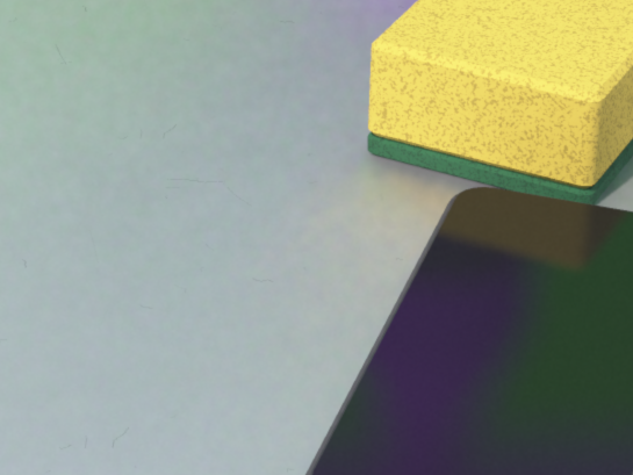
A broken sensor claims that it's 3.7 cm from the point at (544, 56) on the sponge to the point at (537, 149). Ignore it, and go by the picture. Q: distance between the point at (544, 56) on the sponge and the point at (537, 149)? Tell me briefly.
~2.7 cm
